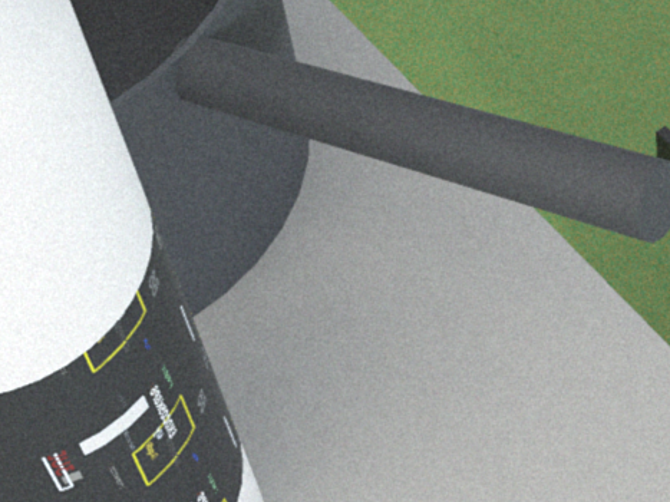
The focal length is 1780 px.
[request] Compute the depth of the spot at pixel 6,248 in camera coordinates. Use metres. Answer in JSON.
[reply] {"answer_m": 0.4}
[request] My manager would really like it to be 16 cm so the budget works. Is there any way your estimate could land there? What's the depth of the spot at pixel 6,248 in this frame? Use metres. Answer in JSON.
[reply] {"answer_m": 0.4}
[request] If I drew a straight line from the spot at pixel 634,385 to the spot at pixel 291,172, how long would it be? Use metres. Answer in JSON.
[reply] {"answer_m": 0.147}
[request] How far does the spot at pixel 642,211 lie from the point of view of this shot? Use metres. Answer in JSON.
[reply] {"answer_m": 0.458}
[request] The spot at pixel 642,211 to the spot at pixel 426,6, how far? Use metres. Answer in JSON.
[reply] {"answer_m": 2.444}
